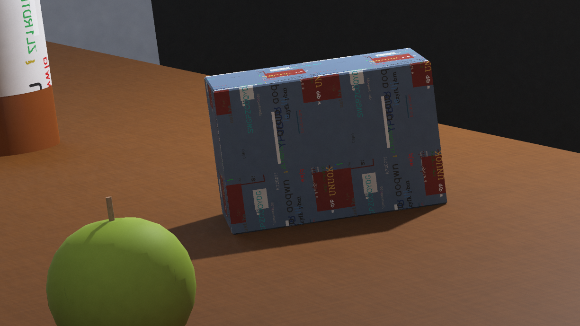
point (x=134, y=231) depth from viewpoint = 1025 mm.
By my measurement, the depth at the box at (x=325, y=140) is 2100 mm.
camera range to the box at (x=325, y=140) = 2100 mm.
